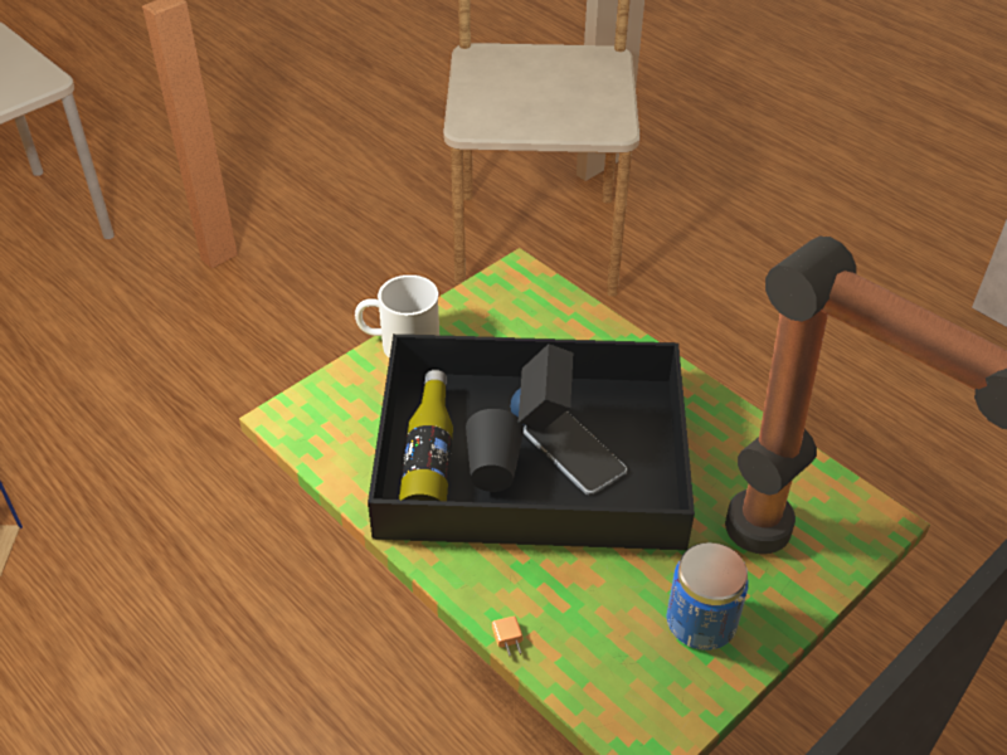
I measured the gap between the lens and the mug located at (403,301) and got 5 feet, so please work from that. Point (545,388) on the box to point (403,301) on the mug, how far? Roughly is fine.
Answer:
Straight line: 1 foot.
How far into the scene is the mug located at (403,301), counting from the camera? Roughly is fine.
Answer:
It's 5 feet.
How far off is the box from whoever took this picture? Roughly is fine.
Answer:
The depth is 4 feet.
